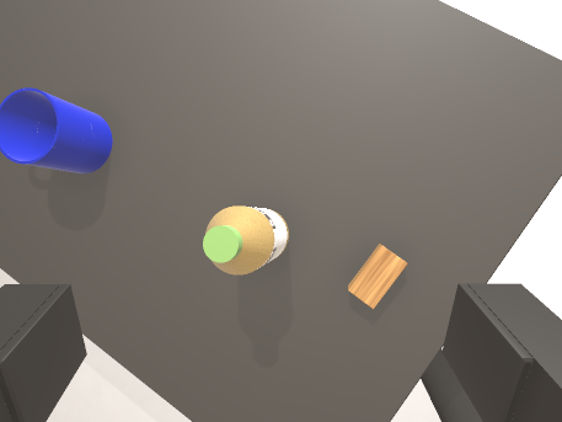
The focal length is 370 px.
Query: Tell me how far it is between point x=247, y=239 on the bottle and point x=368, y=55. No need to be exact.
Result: 0.27 m
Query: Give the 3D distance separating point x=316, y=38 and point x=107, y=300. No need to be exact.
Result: 0.43 m
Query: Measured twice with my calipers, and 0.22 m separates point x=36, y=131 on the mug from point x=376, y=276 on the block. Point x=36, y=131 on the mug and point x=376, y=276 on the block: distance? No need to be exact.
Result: 0.22 m
